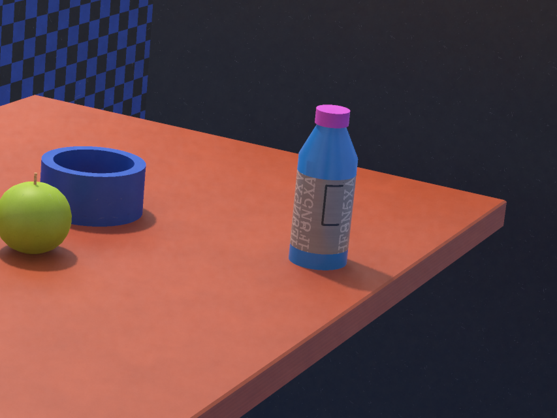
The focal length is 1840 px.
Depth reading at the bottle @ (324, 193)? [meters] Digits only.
1.61
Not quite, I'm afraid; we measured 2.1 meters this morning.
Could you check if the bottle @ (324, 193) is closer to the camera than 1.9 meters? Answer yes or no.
no
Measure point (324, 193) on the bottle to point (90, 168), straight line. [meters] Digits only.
0.35
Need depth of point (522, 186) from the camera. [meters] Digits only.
2.84
